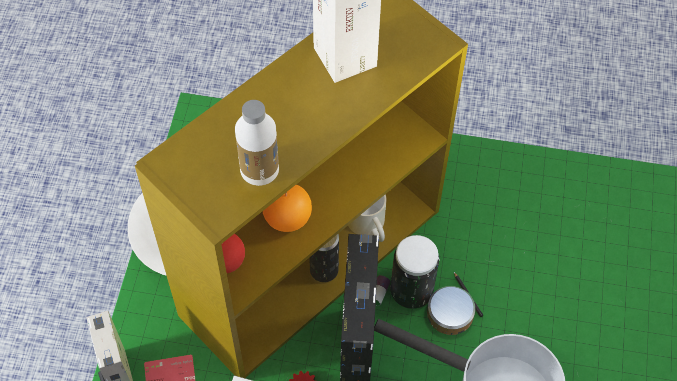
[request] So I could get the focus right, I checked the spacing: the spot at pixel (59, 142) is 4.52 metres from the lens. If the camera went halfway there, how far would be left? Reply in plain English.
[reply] It works out to 2.26 metres.
